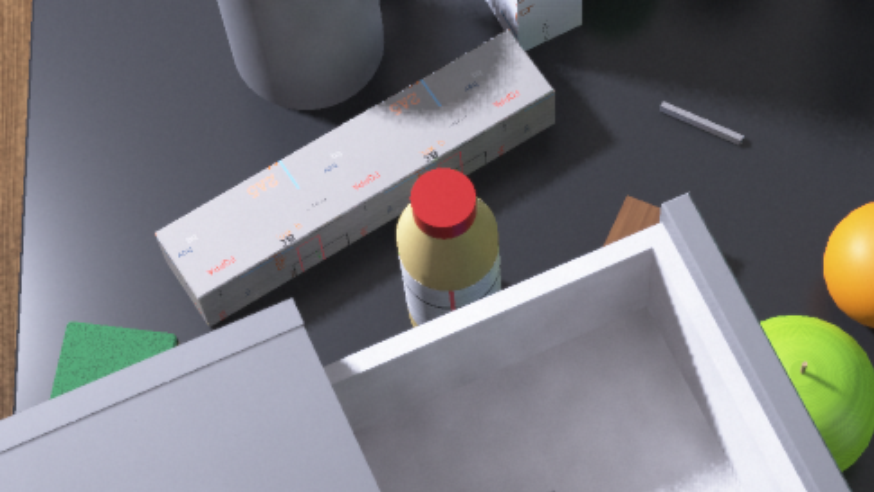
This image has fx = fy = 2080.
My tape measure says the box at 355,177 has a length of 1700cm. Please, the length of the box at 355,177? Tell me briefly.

About 21.4cm, going by the photo. Is 1700cm a typo?

